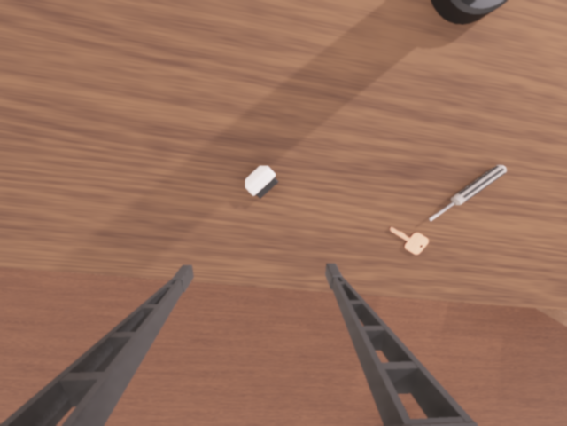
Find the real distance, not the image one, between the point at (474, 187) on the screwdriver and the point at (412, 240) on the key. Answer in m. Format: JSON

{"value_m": 0.096}

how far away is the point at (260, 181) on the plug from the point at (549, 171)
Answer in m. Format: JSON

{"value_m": 0.376}

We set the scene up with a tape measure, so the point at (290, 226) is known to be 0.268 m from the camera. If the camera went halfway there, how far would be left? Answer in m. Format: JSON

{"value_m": 0.134}

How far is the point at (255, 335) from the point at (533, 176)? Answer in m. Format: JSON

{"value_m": 1.506}

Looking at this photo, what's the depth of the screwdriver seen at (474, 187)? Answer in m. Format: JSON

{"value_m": 0.257}

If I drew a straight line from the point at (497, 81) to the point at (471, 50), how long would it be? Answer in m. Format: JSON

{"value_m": 0.048}

